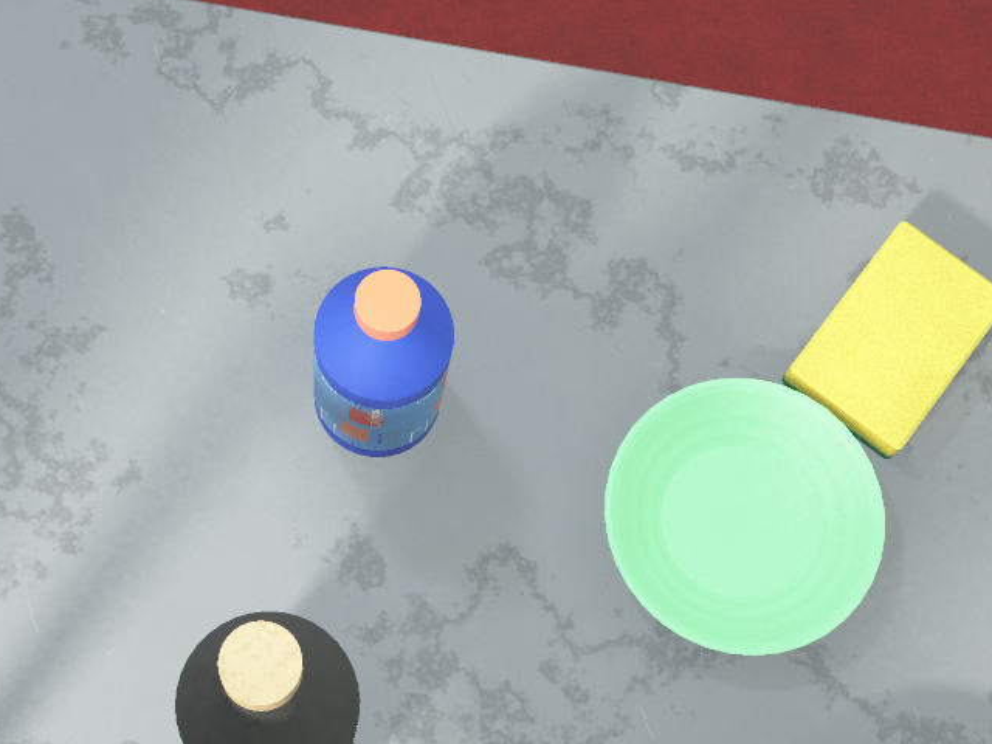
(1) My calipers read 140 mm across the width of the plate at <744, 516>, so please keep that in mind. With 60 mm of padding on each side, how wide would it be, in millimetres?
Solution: 260 mm
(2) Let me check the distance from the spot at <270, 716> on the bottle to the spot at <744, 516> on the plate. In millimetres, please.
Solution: 366 mm
